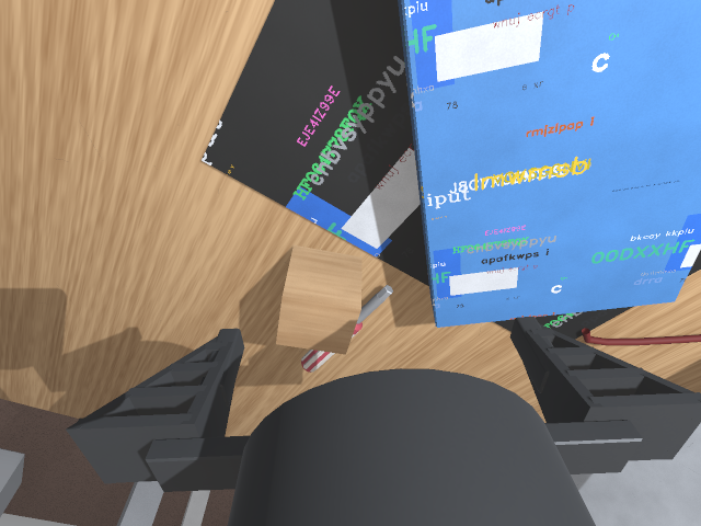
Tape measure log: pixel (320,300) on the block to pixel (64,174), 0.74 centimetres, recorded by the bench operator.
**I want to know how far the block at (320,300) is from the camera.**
roughly 23.6 centimetres

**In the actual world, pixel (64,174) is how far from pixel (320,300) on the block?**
Roughly 17.5 centimetres. The 0.74 centimetres figure must have the wrong number or unit.

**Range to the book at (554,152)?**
roughly 18.4 centimetres

